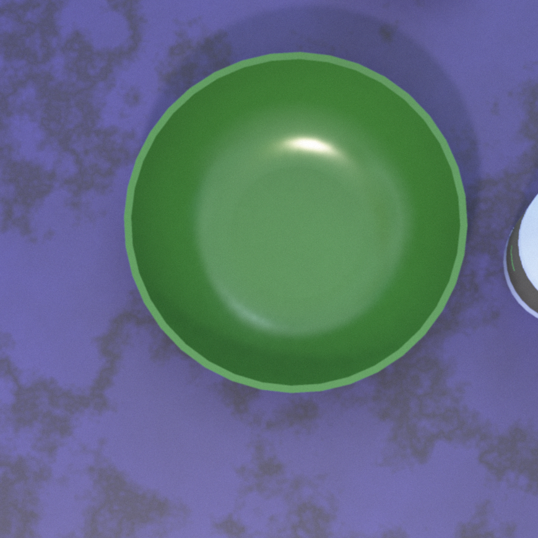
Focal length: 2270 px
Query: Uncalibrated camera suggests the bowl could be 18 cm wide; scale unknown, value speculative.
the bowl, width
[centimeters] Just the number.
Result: 14.3
